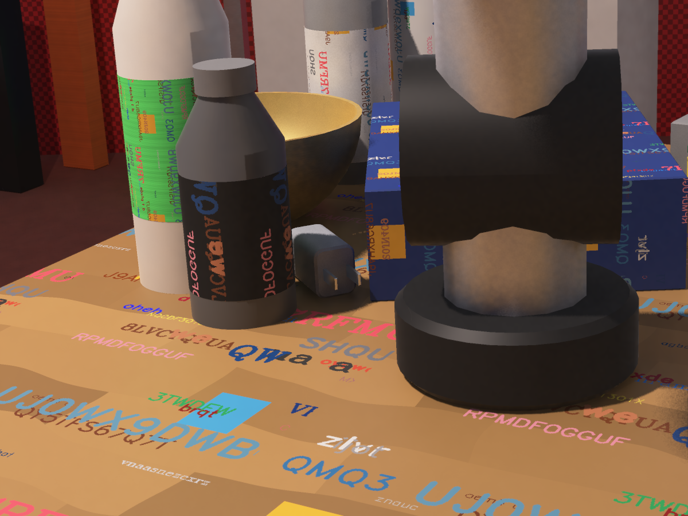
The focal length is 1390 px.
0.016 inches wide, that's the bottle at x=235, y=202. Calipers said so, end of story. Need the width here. I think there's been a mix-up: it looks like 2.1 inches, not 0.016 inches.
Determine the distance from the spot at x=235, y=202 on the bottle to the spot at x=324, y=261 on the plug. approximately 2.7 inches
